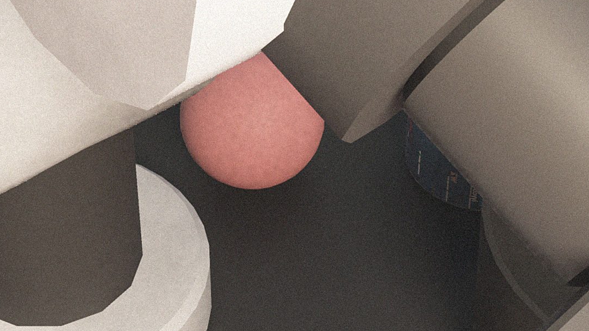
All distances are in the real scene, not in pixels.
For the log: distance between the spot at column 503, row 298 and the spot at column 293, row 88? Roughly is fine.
approx 17 cm

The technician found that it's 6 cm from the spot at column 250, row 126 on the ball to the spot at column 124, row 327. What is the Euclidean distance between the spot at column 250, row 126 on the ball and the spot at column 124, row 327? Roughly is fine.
I get 6 cm.

